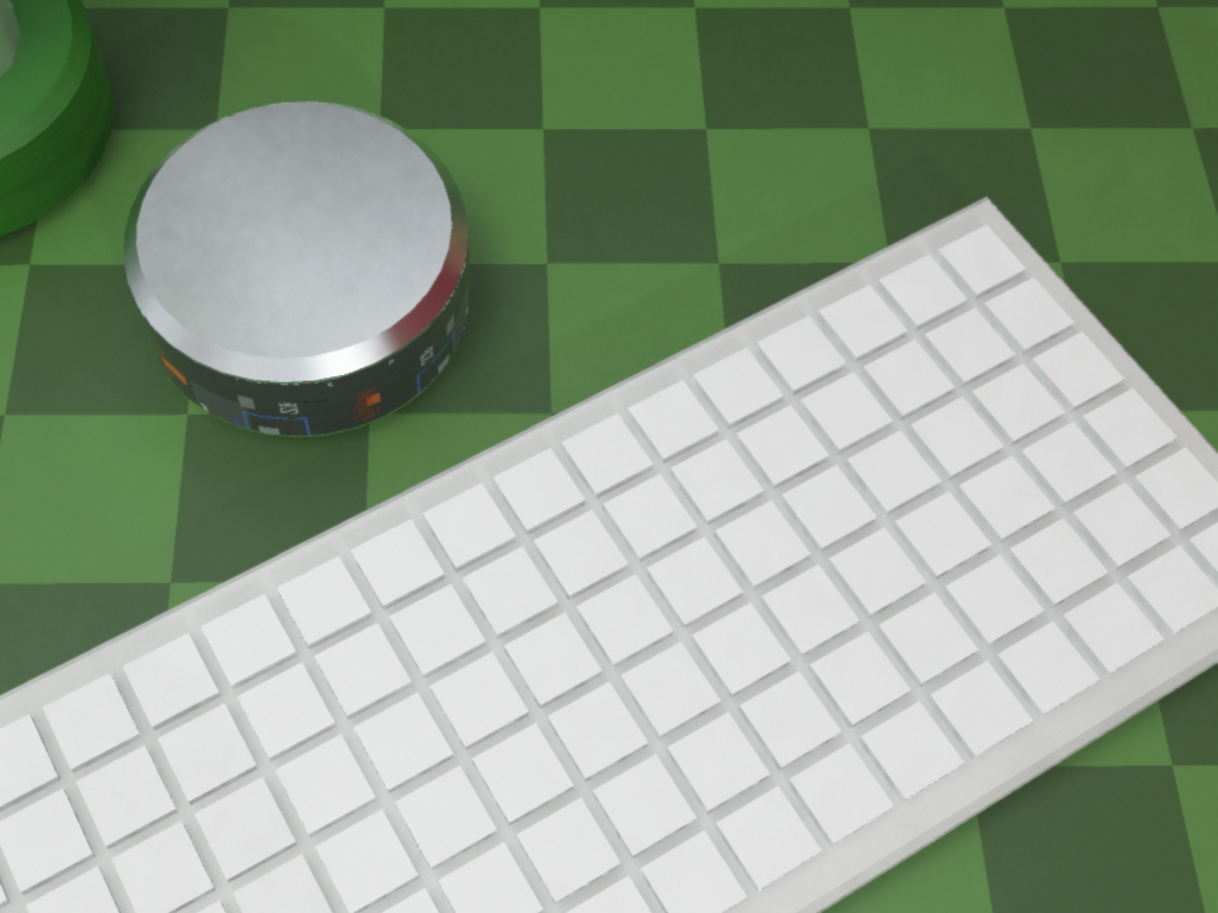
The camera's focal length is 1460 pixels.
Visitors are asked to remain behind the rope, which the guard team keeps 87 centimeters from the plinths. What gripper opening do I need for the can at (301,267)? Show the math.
Distance ~ 35.6 cm
Opposite edges: (125, 268), (468, 268)
Size in pixels = 468 - 125 = 343 px
Actual size = distance * size in pixels / focal length = 35.6 * 343 / 1460 = 8.4 cm
